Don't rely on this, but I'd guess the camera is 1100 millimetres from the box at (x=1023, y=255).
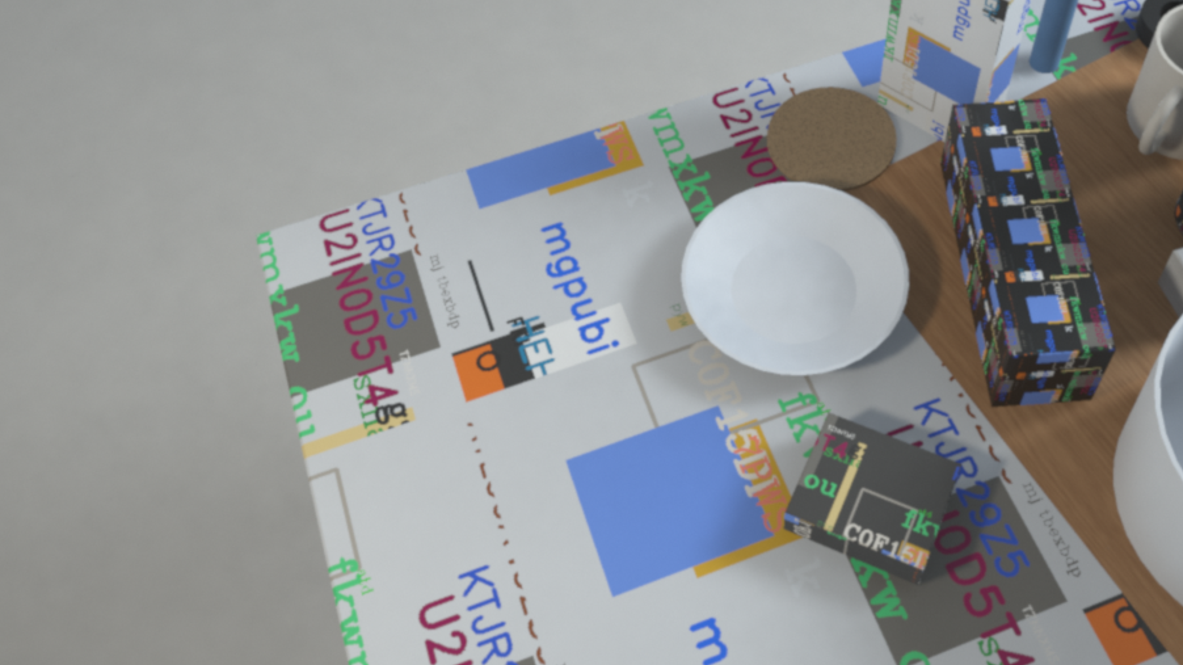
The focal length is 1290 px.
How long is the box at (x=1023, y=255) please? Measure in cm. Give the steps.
Distance from the camera ≈ 88.3 cm
Edge pixels: (995, 101), (1058, 401)
Size in the image = sqrt((1058 - 995)^2 + (401 - 101)^2) = 307 px
Real size = distance from the camera * size in the image / focal length = 88.3 * 307 / 1290 = 21.0 cm
